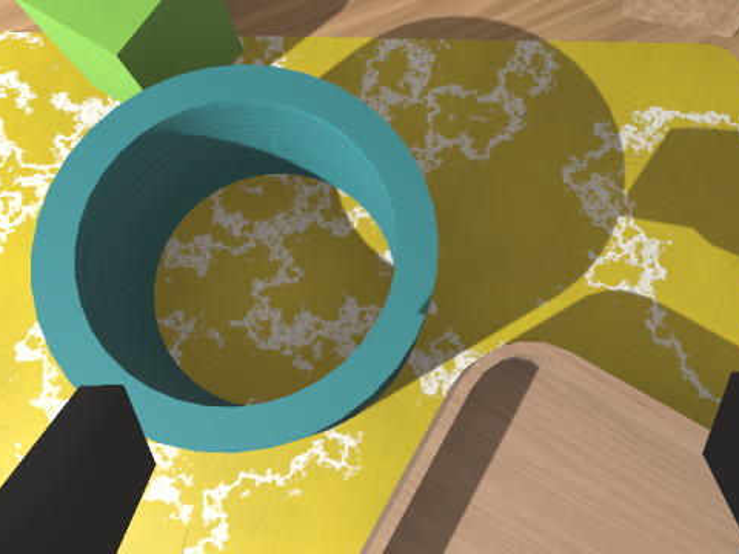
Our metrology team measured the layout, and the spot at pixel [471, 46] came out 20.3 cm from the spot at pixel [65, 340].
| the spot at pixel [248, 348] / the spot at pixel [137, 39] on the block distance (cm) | 11.8 |
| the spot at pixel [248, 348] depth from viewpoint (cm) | 24.2 |
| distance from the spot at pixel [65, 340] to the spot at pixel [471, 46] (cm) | 20.3 |
